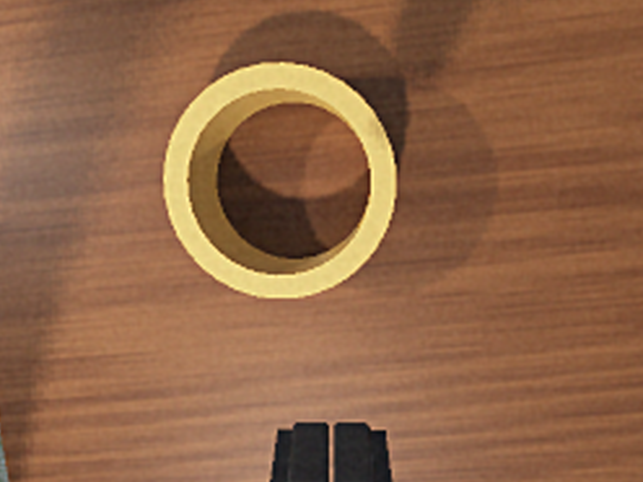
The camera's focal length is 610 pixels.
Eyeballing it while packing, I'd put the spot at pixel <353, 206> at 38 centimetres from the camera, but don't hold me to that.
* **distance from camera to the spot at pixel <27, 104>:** 30.2 centimetres.
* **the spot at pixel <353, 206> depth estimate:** 29.4 centimetres.
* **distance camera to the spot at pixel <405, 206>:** 29.2 centimetres.
